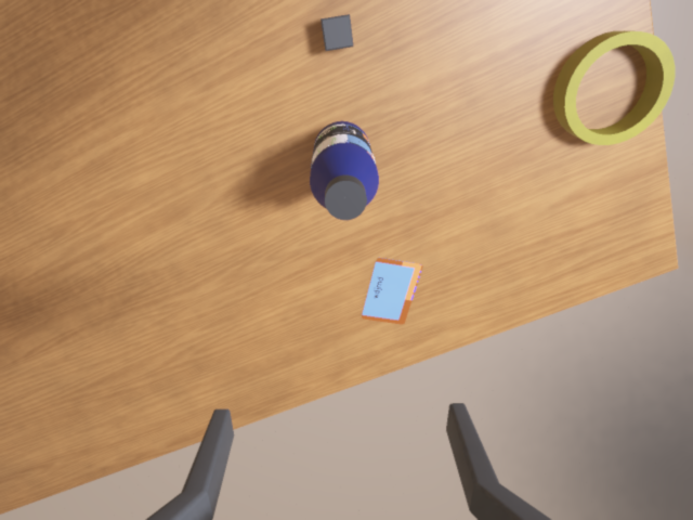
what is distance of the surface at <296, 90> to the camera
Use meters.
0.405

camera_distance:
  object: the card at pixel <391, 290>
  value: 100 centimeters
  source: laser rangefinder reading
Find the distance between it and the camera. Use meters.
1

